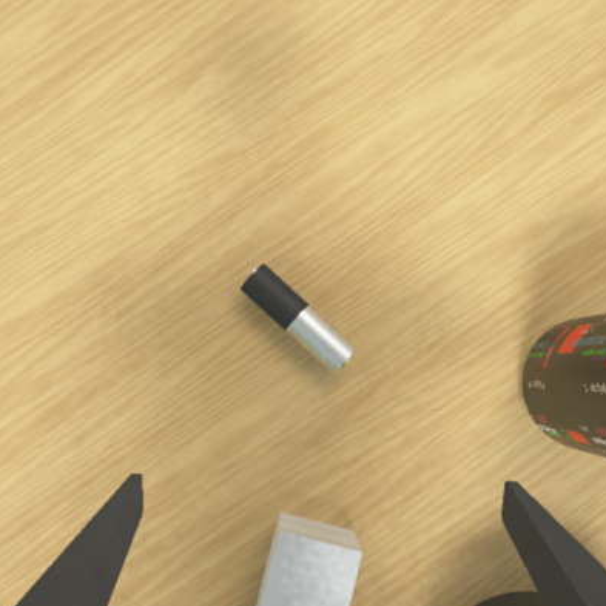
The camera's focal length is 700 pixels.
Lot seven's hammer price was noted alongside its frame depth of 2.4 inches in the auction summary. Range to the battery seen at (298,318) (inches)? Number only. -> 10.6
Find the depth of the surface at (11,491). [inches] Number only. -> 10.8
